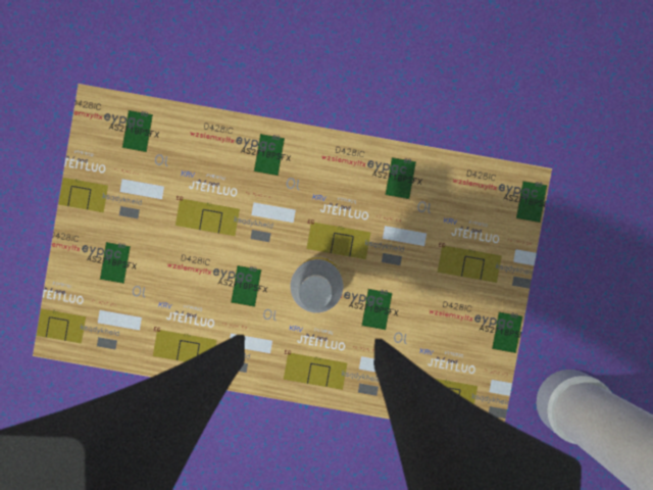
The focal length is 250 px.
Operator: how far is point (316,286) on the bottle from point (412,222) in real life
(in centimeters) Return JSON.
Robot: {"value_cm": 18.3}
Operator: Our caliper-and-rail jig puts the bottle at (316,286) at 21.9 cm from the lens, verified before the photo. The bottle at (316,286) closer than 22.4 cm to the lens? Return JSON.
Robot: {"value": true}
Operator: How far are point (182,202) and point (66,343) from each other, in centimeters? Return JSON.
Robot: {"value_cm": 23.8}
